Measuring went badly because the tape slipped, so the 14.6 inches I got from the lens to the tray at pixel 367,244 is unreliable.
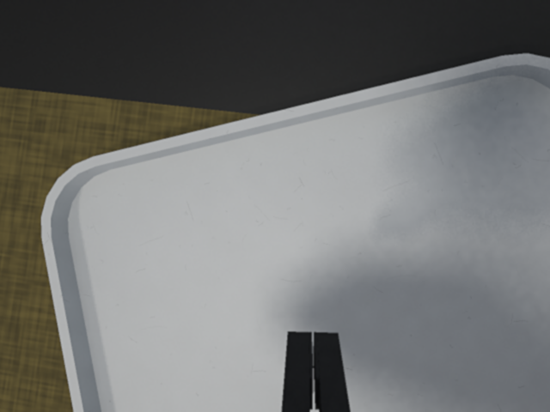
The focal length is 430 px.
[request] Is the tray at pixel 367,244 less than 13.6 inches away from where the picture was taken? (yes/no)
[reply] Yes.
